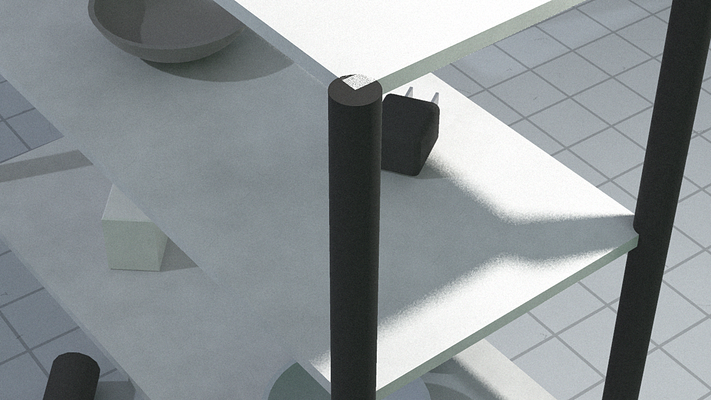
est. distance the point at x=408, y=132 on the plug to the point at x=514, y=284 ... 8.7 centimeters.
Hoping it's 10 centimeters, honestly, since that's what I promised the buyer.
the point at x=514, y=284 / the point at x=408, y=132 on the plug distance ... 8.7 centimeters.
